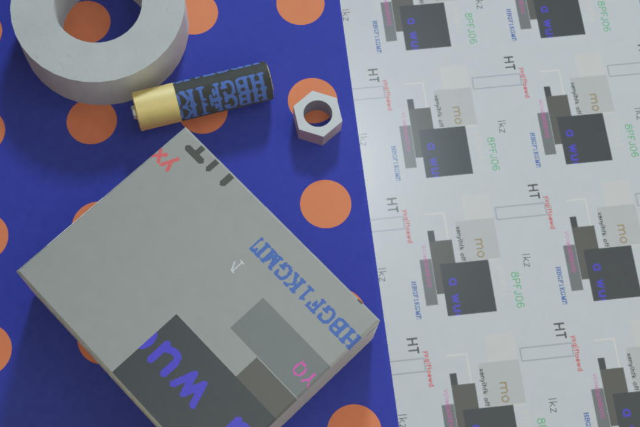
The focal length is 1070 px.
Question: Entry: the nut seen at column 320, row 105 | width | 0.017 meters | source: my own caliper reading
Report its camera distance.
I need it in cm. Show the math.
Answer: Actual size = 1.7 cm, as given
Edge pixels: (294, 123), (340, 112)
Size in pixels = sqrt((340 - 294)**2 + (123 - 112)**2) = 47 px
Depth = focal length * actual size / size in pixels = 1070 * 1.7 / 47 = 38.7 cm
